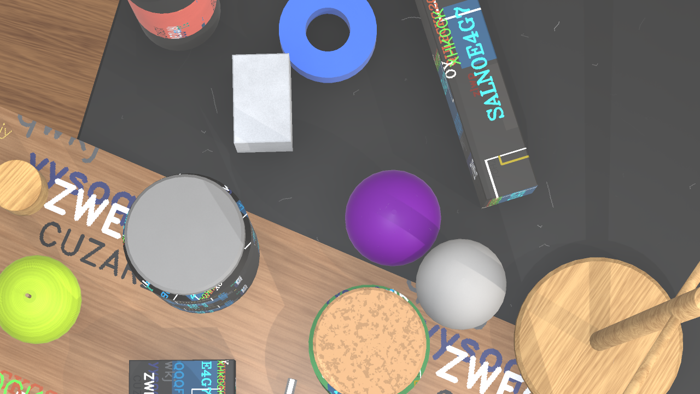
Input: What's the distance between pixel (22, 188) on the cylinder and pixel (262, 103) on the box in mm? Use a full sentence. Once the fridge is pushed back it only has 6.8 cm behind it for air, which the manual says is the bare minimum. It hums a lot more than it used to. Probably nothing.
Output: The straight-line distance between pixel (22, 188) on the cylinder and pixel (262, 103) on the box is 177 mm.
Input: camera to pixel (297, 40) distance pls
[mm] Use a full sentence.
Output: The distance from the camera to pixel (297, 40) is 1286 mm.
